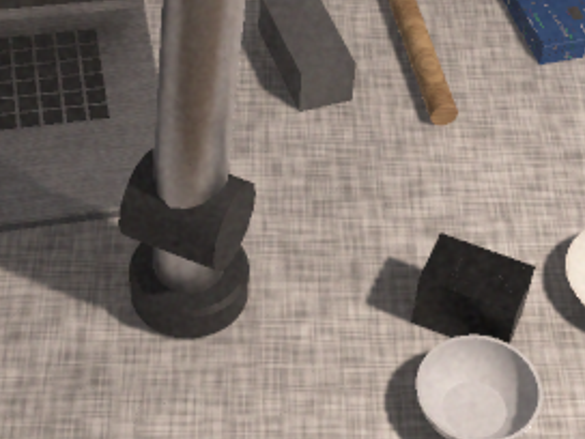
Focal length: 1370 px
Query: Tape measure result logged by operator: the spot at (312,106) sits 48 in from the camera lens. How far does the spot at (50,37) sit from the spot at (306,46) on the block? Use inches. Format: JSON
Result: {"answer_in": 9.2}
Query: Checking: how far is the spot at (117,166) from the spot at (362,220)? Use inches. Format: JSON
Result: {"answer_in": 8.2}
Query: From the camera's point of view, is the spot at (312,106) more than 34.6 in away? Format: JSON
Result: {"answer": true}
